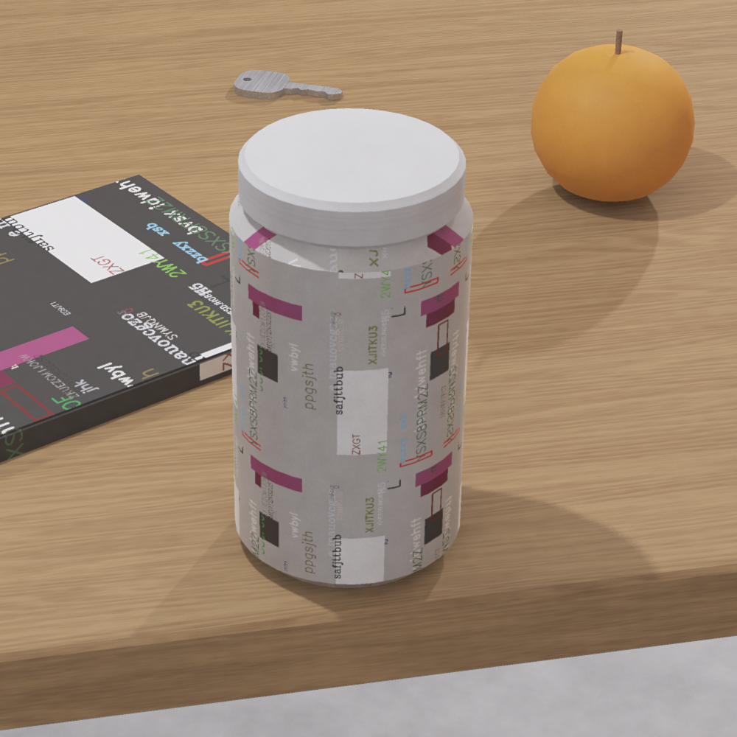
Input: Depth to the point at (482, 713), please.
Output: 78.3 inches
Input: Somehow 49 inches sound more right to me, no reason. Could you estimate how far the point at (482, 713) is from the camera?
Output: 78.3 inches
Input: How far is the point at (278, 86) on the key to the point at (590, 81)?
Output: 7 inches
